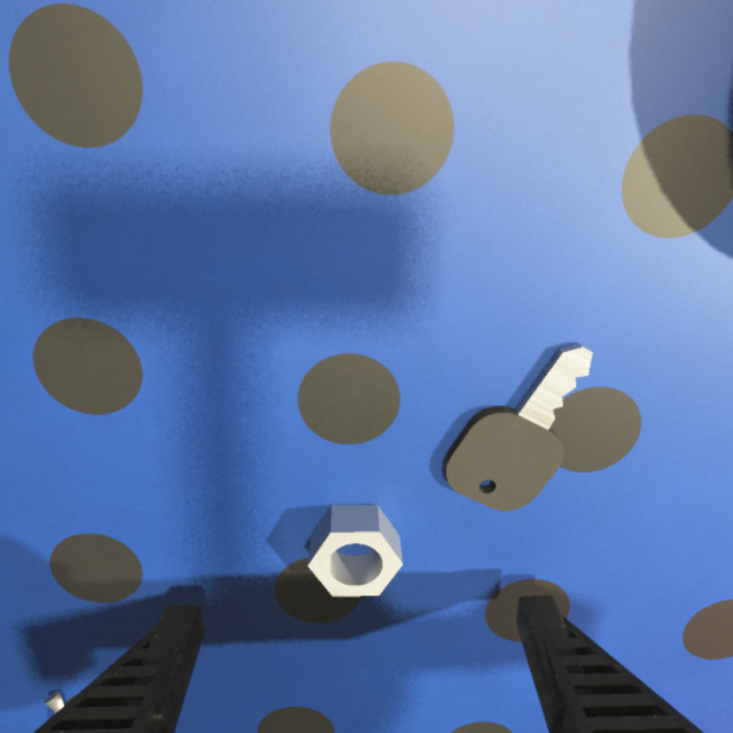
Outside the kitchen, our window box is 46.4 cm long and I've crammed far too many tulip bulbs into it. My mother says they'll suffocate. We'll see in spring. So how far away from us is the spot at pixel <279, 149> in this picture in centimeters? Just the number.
11.1
